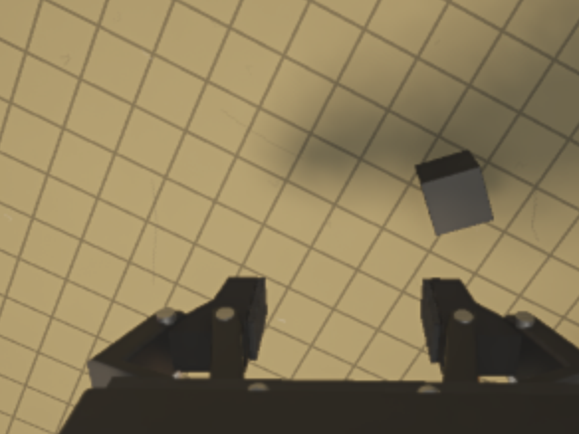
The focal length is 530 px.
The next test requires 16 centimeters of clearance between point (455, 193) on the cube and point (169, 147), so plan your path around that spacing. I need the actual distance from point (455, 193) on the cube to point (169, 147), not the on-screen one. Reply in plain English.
A straight line from point (455, 193) on the cube to point (169, 147) would be 12 centimeters long.
